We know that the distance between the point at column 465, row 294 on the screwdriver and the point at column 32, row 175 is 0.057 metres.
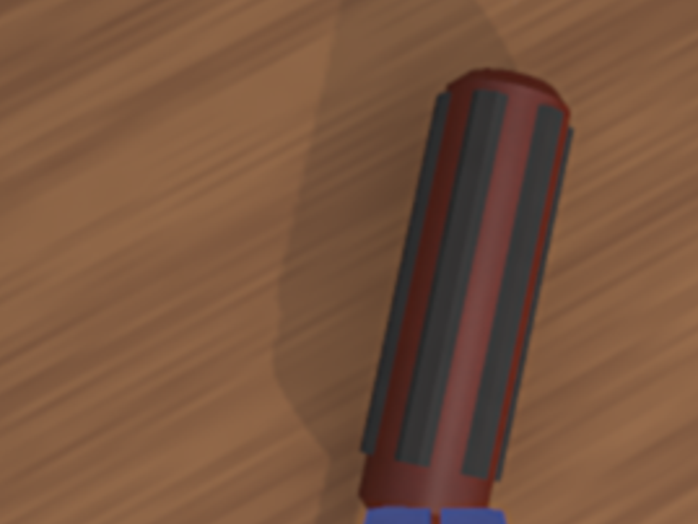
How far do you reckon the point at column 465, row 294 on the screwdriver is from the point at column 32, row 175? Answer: The stated value is 0.057 metres.
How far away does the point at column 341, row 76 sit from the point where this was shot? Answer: It's 0.172 metres away.
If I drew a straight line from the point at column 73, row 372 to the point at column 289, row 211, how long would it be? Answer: 0.033 metres
